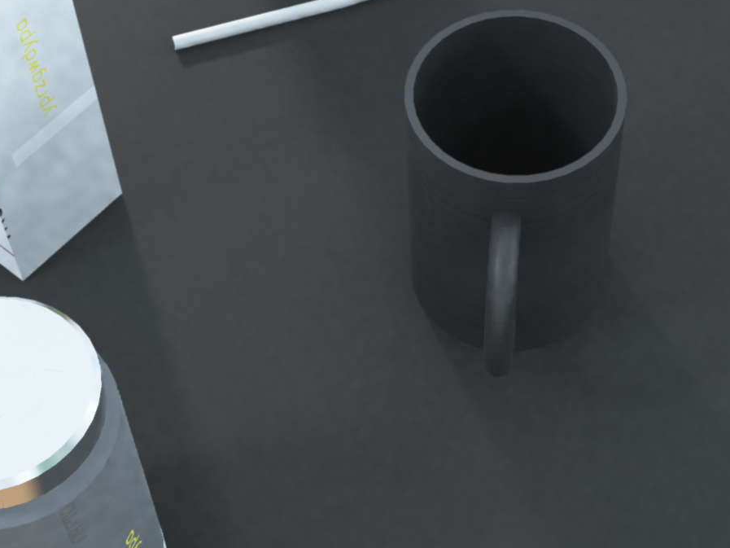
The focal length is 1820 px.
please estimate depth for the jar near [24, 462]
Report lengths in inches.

~20.2 inches.

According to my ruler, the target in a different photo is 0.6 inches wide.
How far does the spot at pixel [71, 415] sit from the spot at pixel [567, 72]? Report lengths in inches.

~9 inches.

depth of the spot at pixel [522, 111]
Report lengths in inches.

~26.5 inches.

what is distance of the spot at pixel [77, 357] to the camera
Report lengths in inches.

~20.9 inches.

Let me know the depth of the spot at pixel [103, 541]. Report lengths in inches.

~22 inches.

